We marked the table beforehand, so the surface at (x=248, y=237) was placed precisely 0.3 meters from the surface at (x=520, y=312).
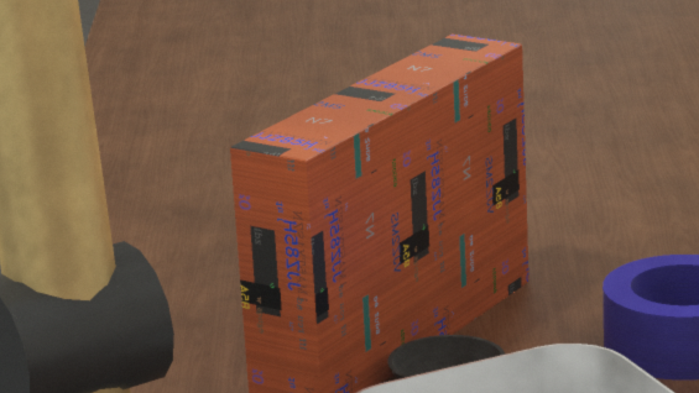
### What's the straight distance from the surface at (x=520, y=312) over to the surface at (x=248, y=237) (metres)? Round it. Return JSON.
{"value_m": 0.3}

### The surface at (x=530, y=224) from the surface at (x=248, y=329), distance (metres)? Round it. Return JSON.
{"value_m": 0.4}

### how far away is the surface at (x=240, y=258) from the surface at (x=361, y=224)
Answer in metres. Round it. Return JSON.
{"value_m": 0.1}

